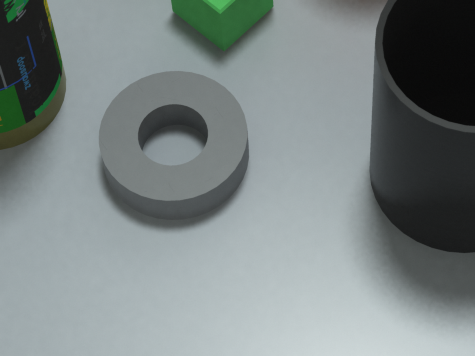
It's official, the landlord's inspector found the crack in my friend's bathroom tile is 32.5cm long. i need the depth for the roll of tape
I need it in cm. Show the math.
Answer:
Actual size ~ 6.7 cm
Edge pixels: (102, 159), (247, 130)
Size in pixels = sqrt((247 - 102)**2 + (159 - 130)**2) = 148 px
Focal length ~ 1740 px
Distance = focal length * actual size / size in pixels = 1740 * 6.7 / 148 = 78.8 cm
